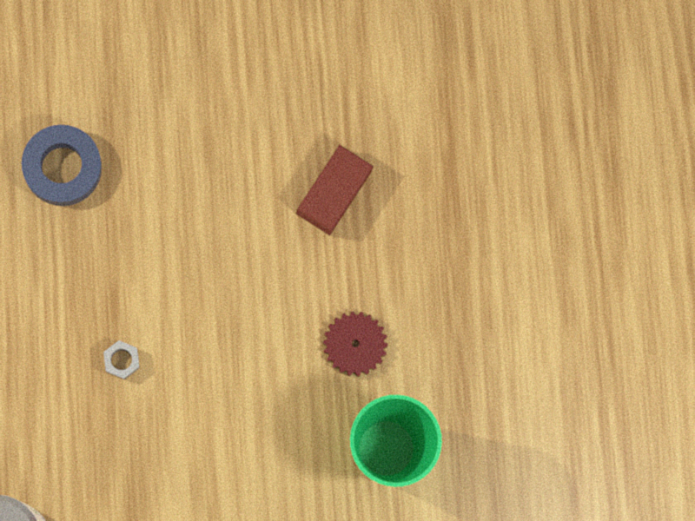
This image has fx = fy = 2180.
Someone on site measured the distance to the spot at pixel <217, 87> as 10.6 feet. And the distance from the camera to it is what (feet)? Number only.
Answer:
10.6
